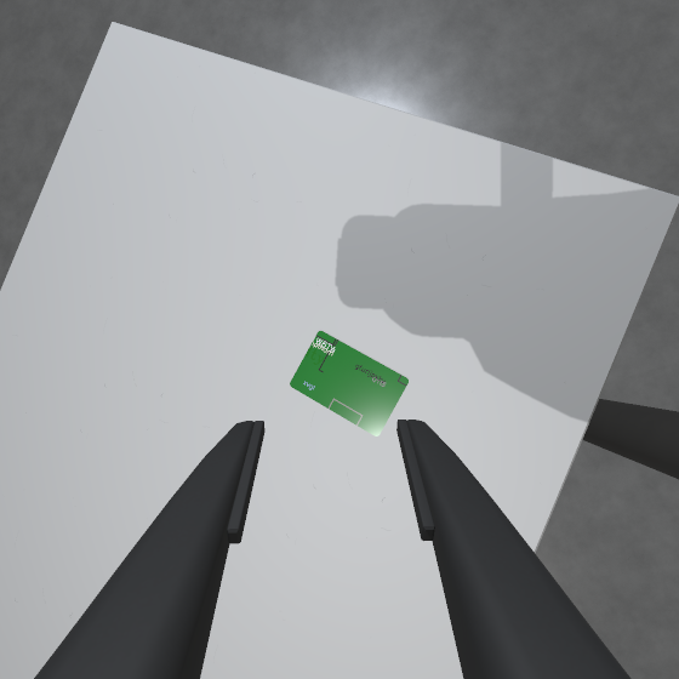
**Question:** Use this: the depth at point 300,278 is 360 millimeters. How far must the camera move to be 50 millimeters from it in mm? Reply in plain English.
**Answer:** Going by the figure you gave, it's 310 millimeters.

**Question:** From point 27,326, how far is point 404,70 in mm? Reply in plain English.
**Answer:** From point 27,326 to point 404,70 it is 1051 millimeters.

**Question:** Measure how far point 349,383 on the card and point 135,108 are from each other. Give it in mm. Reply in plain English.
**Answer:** In the real scene, point 349,383 on the card and point 135,108 are separated by 328 millimeters, point to point.

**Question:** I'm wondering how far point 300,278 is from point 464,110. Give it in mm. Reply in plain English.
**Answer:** The straight-line distance between point 464,110 and point 300,278 is 913 millimeters.

